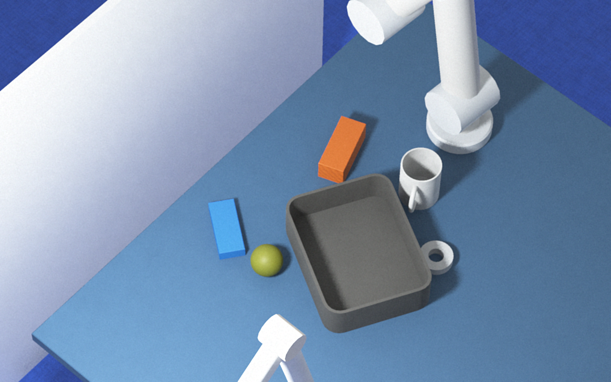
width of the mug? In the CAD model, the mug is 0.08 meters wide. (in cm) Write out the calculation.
Actual size ≈ 8.0 cm (your figure)
There's nothing to calculate: the width is 8.0 cm.
